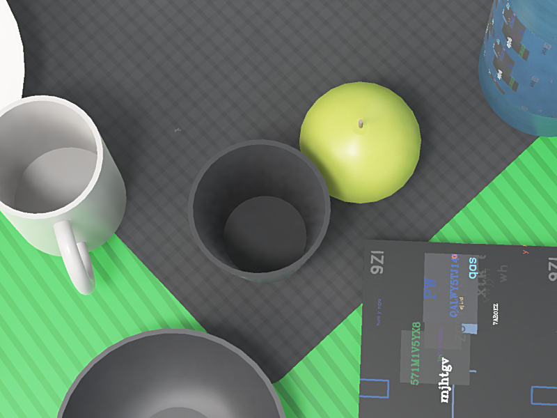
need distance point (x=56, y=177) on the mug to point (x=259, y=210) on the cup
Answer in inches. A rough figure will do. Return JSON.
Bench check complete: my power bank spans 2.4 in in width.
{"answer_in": 5}

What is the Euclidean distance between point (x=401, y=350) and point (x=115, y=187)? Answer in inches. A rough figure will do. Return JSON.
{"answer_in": 8}

